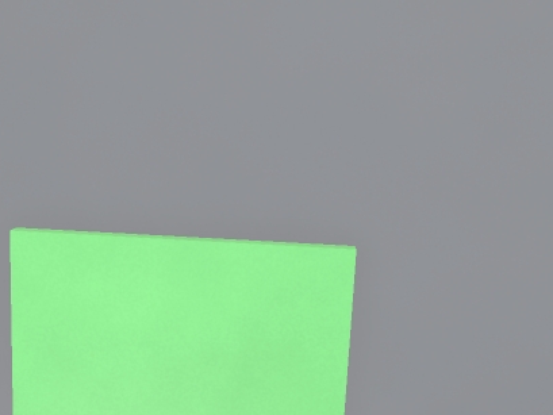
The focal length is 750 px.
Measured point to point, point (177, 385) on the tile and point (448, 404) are 6.6cm apart.
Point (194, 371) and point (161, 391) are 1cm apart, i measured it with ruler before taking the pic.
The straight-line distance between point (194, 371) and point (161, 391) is 1cm.
